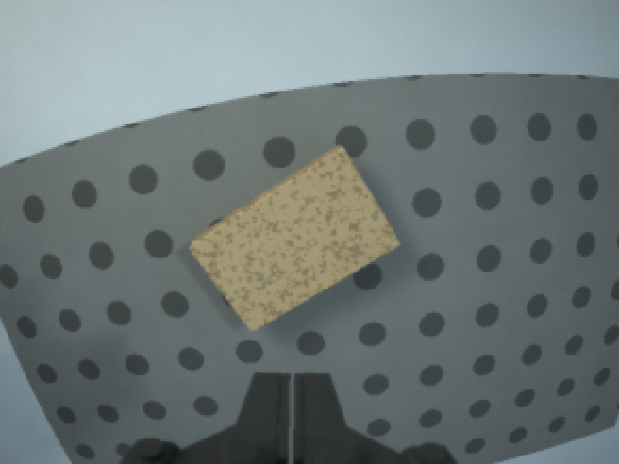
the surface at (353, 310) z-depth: 29 centimeters.
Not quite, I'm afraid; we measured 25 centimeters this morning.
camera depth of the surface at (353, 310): 25 centimeters.
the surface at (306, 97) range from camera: 22 centimeters.
